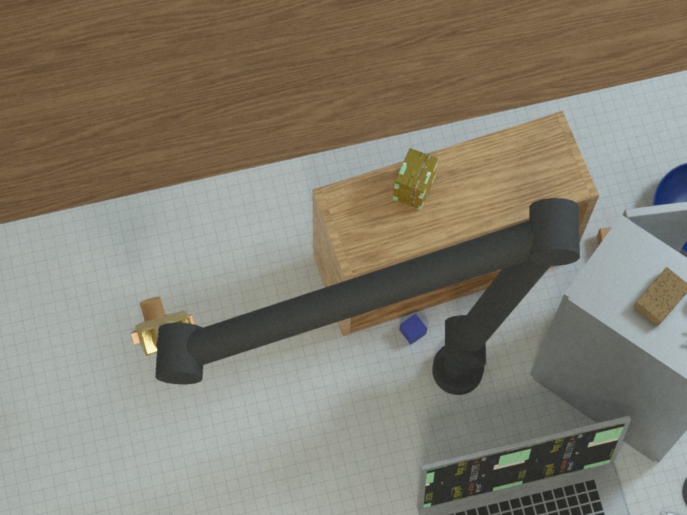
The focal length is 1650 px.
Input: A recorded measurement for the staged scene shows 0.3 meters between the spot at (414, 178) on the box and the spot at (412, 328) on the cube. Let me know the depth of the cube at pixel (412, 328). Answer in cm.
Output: 227 cm.
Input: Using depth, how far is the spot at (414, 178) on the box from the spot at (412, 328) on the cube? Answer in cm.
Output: 30 cm.
